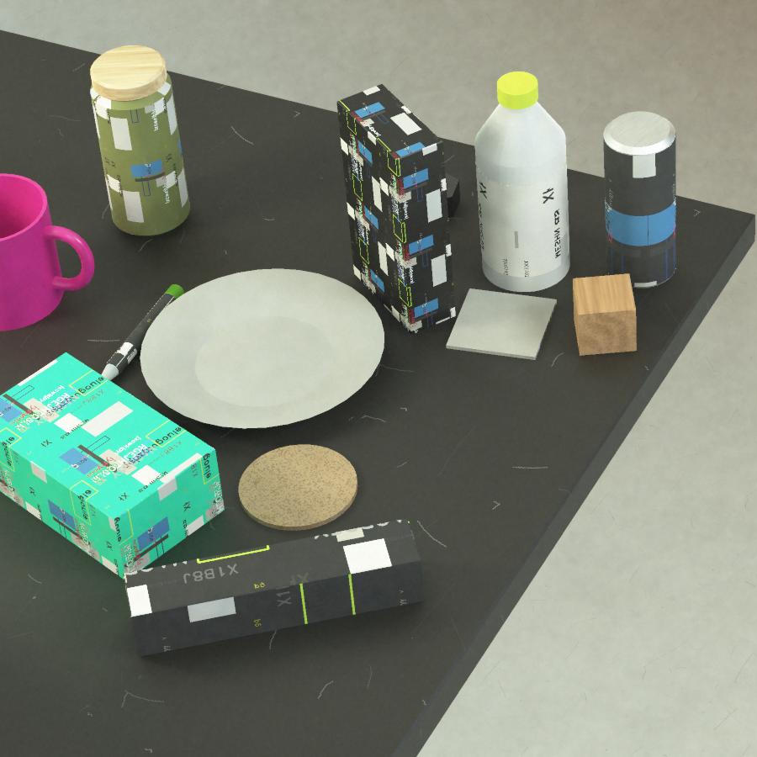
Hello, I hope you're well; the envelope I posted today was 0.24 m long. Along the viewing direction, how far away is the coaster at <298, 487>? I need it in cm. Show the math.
Actual size ≈ 8.5 cm
Edge pixels: (238, 493), (356, 481)
Size in the image = √((356 - 238)² + (493 - 481)²) = 119 px
Focal length ≈ 2710 px
Depth = focal length × actual size / size in the image = 2710 × 8.5 / 119 = 193.6 cm
